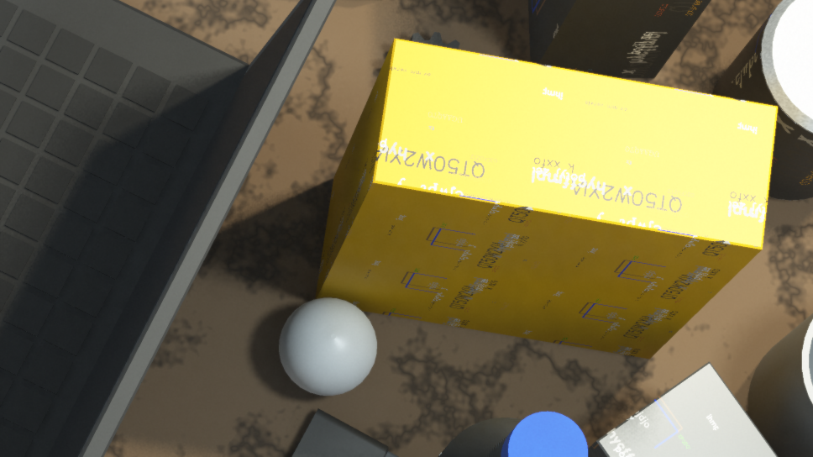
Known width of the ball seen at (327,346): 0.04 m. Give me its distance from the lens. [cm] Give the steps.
True size ≈ 4.0 cm, as given
Endpoints: (285, 325), (371, 368)
Size in pixels = √((371 - 285)² + (368 - 325)²) = 96 px
Focal length ≈ 3130 px
Depth = focal length × true size / size in pixels = 3130 × 4.0 / 96 = 130.4 cm
